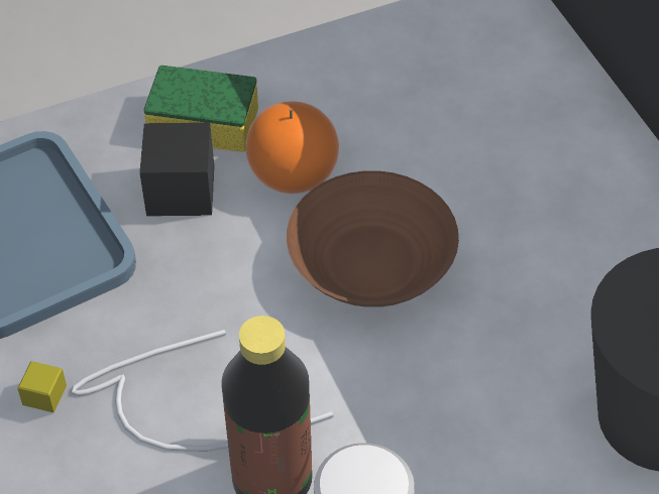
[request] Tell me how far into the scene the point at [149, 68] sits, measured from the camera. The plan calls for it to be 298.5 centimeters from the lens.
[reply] about 240.2 centimeters
